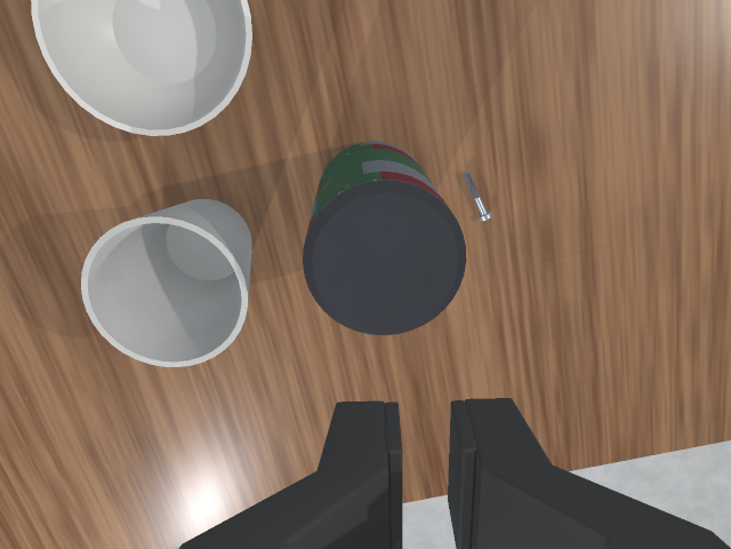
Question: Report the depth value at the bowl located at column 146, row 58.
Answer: 302 mm

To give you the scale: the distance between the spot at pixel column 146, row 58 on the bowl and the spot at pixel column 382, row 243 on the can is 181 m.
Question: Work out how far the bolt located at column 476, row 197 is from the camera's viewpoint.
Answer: 332 mm

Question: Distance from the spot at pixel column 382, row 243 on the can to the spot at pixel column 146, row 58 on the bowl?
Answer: It looks closer to 181 mm, so I'd double-check that 181 m.

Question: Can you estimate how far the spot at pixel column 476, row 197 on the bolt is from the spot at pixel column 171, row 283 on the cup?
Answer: 187 mm

